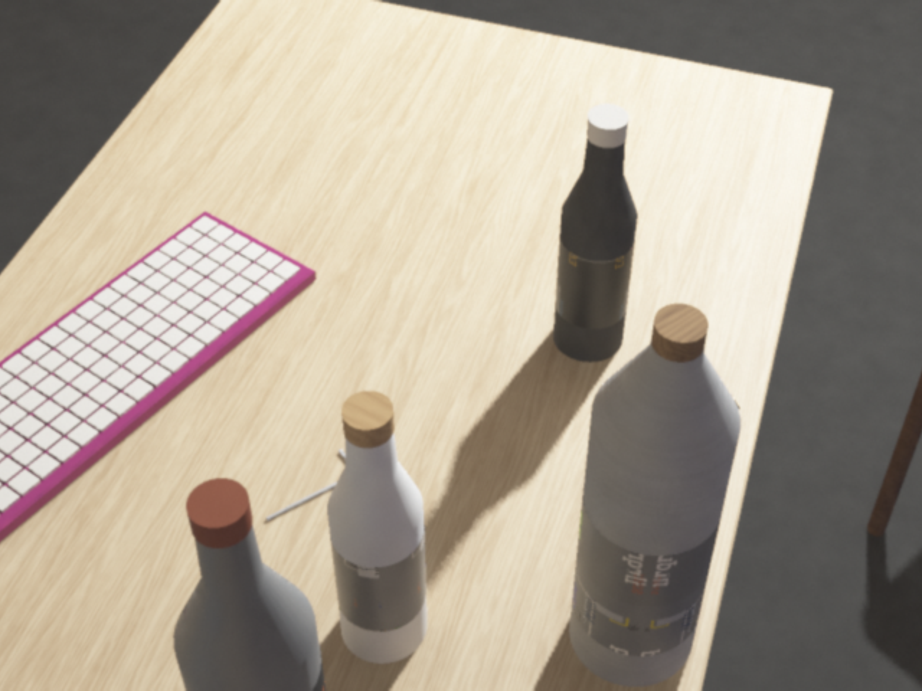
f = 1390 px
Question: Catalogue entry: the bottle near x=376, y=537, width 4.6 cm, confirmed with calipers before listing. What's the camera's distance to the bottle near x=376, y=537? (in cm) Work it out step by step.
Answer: Real size = 4.6 cm (given)
Edges: (329, 528), (423, 524)
Size in pixels = √((423 - 329)² + (528 - 524)²) = 94 px
Depth = focal length · real size / size in pixels = 1390 · 4.6 / 94 = 68.0 cm
